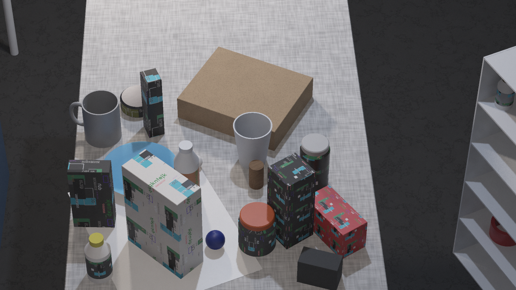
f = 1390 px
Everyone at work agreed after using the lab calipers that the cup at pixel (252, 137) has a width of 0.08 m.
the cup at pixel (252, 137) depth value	3.2 m
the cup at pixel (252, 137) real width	0.08 m
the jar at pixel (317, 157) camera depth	3.06 m
